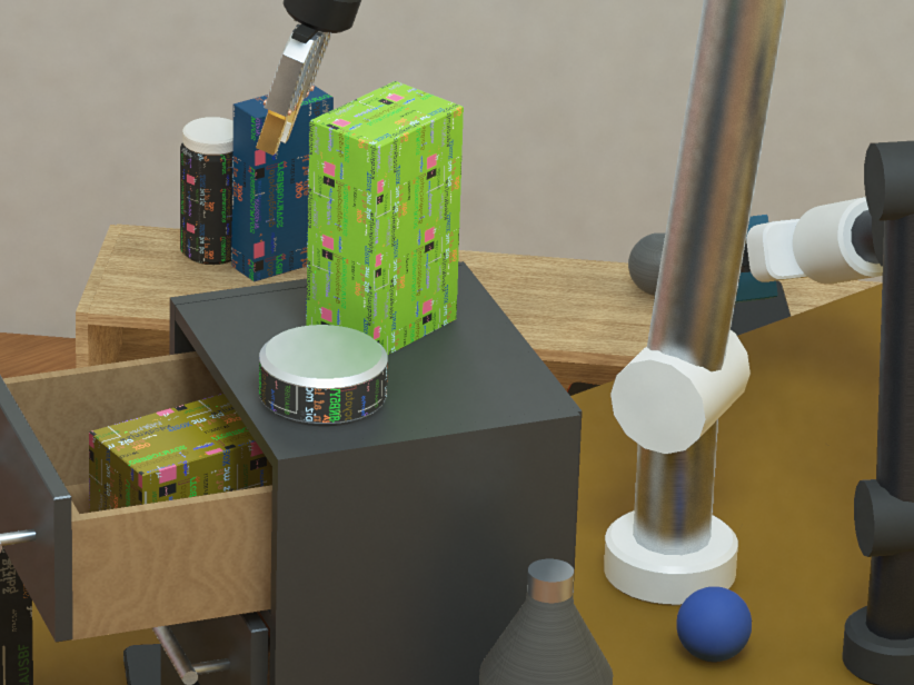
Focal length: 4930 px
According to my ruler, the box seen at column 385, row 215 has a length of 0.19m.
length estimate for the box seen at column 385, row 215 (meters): 0.19
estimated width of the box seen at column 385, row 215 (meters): 0.12
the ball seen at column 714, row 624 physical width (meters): 0.06
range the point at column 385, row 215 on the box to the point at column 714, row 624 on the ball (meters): 0.62
